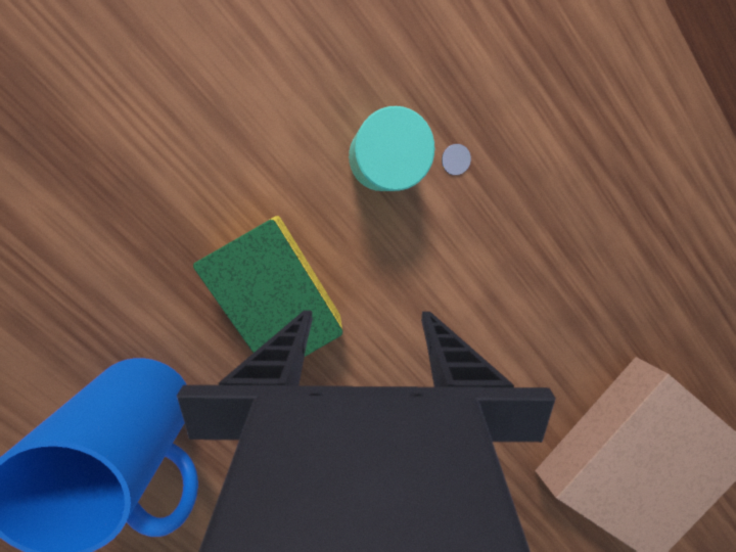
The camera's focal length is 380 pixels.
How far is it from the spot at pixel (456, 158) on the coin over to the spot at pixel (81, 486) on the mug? They're about 35 centimeters apart.
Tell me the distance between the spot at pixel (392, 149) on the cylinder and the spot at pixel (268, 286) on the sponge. Just about 12 centimeters.
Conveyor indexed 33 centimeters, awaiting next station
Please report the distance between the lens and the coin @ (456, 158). 29 centimeters, roughly.
